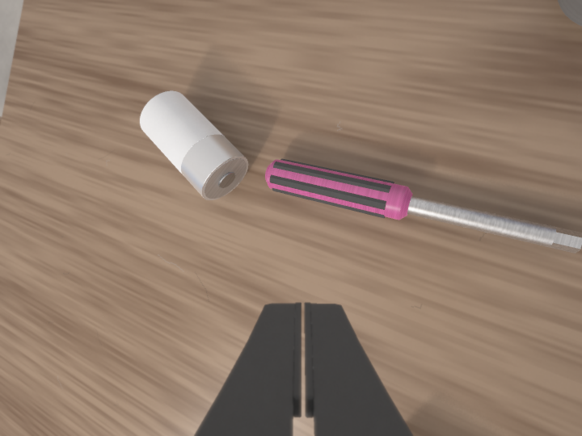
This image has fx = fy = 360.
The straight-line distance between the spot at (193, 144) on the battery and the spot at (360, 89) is 3.7 inches.
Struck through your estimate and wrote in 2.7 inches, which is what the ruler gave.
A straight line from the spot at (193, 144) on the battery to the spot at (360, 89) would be 2.7 inches long.
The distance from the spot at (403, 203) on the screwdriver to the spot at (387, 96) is 1.7 inches.
